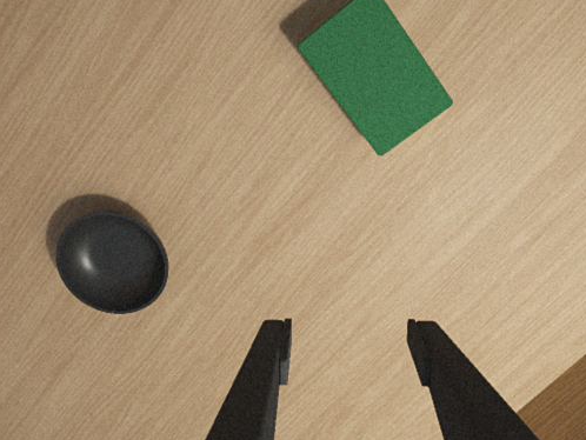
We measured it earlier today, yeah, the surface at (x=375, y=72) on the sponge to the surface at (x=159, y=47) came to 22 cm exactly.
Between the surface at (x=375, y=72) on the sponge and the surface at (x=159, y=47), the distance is 22 cm.
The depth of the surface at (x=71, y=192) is 56 cm.
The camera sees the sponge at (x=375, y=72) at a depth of 45 cm.
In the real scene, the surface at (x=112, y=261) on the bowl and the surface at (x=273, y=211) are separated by 20 cm, point to point.
